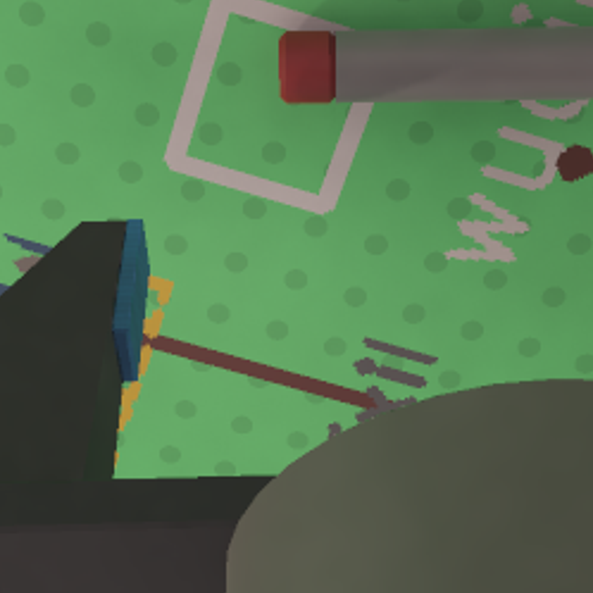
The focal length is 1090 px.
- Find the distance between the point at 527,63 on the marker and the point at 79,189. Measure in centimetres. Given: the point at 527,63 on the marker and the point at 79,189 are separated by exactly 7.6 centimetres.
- 7.6 centimetres
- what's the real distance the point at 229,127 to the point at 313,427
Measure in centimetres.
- I get 6.1 centimetres.
